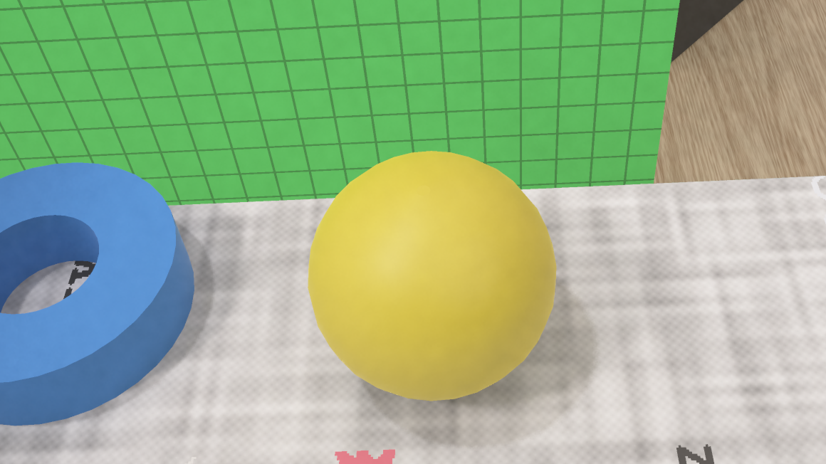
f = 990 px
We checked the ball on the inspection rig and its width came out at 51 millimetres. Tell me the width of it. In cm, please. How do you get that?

Physical size = 5.1 cm (as stated)
So the width is 5.1 cm.
